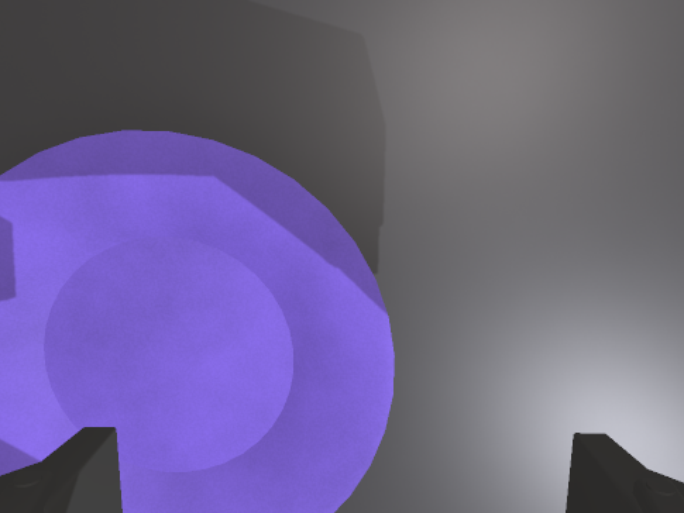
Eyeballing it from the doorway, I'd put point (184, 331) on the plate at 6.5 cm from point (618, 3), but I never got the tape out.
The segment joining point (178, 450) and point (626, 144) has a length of 17.9 cm.
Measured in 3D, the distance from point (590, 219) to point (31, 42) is 18.2 cm.
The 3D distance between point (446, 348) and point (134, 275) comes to 10.5 cm.
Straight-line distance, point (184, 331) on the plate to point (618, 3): 16.9 cm.
